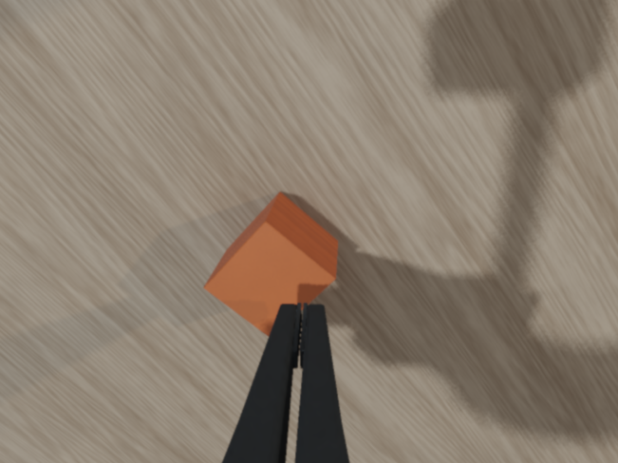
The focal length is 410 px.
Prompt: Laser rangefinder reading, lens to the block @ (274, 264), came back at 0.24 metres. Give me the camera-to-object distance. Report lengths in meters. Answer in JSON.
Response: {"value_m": 0.24}

